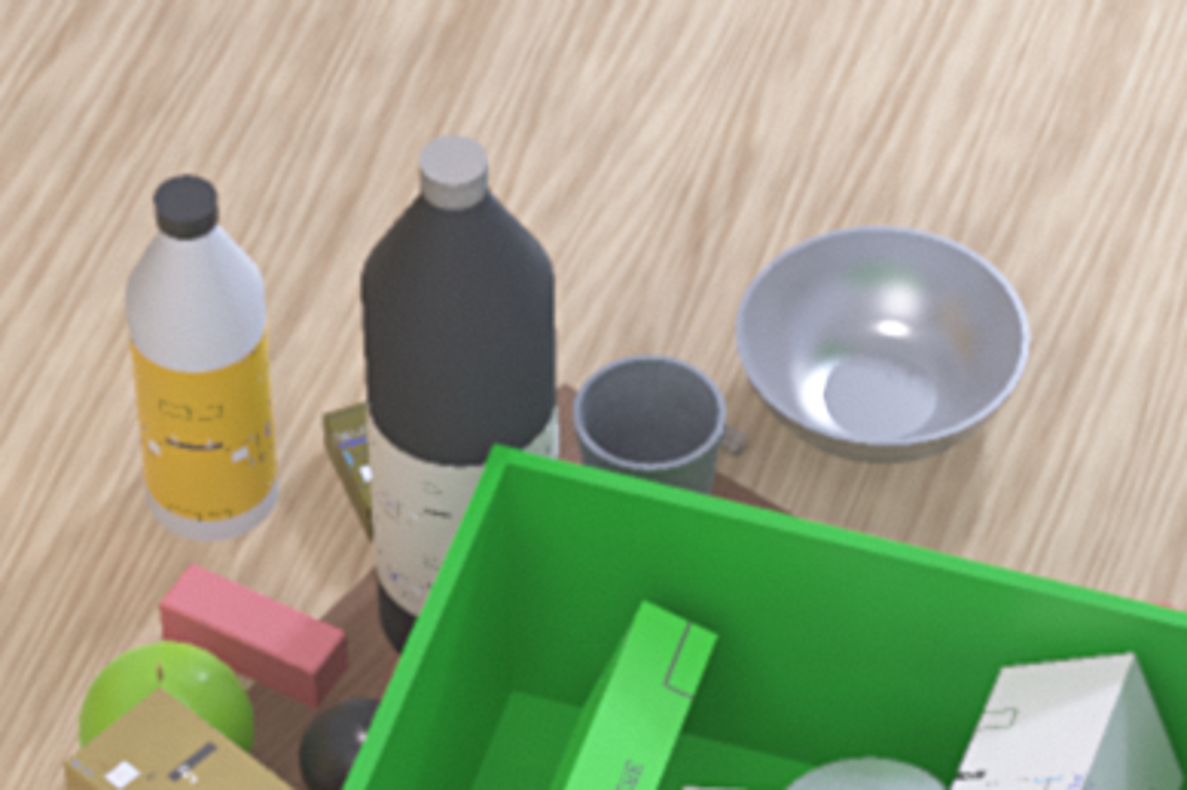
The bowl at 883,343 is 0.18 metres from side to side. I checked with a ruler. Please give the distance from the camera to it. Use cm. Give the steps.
True span = 18.0 cm, as given
Endpoints: (736, 344), (1026, 344)
Apparent span = 1026 - 736 = 290 px
Focal length ≈ 5270 px
Depth = focal length × true span / apparent span = 5270 × 18.0 / 290 = 327.1 cm
